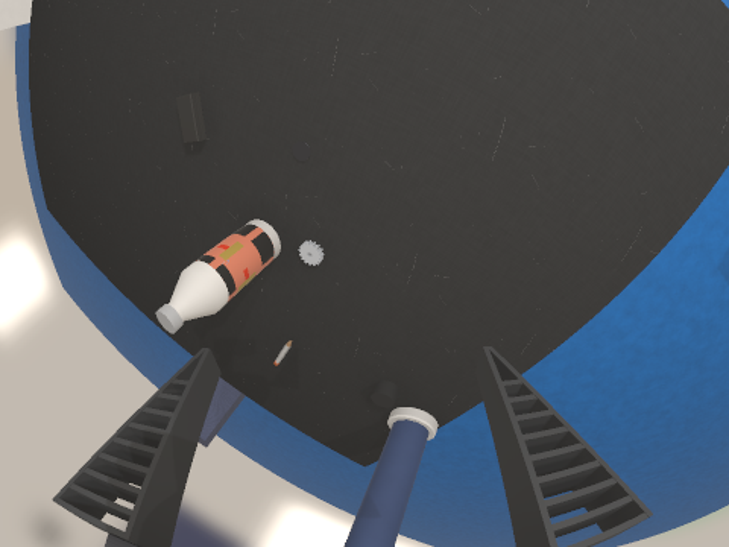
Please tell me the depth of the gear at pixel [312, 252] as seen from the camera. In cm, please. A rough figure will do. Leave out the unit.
40

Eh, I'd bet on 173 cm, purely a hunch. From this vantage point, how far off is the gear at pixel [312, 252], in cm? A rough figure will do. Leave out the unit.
40

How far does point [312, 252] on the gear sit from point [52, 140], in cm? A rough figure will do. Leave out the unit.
91

